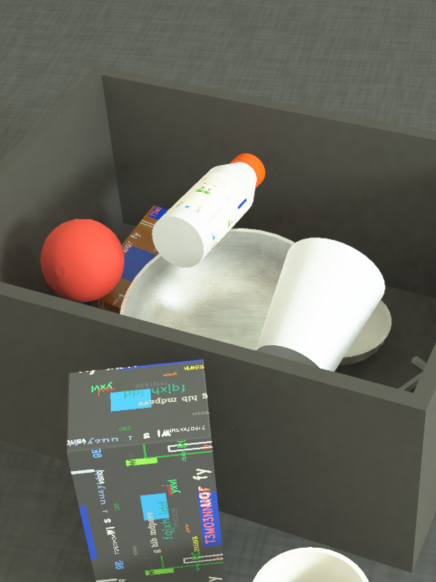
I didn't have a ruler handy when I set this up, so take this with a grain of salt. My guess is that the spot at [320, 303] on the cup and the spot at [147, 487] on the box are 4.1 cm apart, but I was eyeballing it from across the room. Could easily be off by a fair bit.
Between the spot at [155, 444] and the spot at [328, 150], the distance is 38.1 cm.
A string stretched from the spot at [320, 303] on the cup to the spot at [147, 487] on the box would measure 17.9 cm.
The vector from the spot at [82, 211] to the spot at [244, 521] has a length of 34.9 cm.
